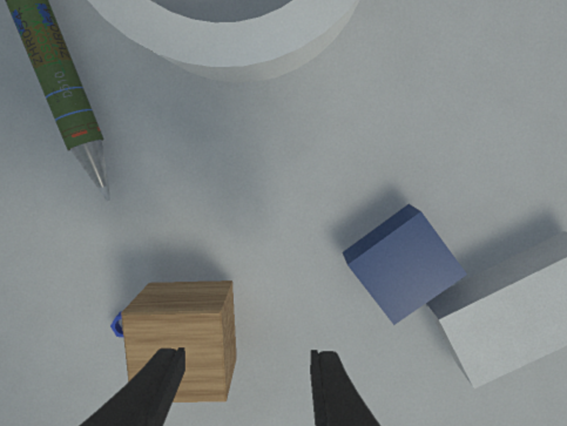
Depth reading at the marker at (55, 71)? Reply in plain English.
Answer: In camera coordinates, the marker at (55, 71) has a depth of 0.178 m.
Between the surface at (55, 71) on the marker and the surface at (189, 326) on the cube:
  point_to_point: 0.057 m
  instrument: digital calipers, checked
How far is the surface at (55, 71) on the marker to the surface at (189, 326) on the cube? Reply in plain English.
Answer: Going straight from the surface at (55, 71) on the marker to the surface at (189, 326) on the cube covers 0.057 m.
